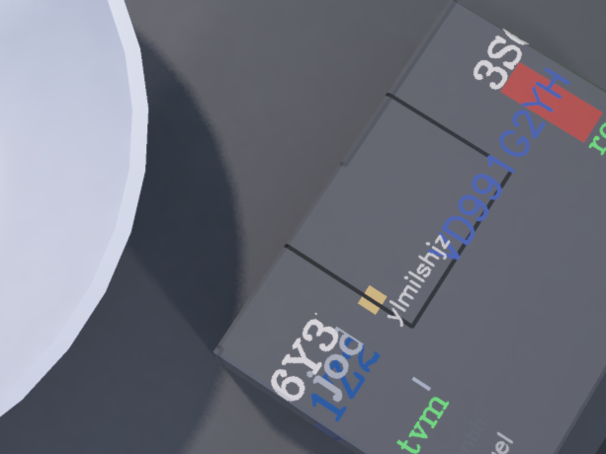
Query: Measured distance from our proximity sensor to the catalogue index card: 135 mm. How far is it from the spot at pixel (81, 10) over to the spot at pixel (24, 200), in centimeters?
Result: 4.4 cm
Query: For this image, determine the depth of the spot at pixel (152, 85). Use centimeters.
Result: 24.5 cm
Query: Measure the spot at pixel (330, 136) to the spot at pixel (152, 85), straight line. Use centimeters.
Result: 4.2 cm
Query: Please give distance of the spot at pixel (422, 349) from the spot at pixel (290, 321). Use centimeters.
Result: 2.6 cm
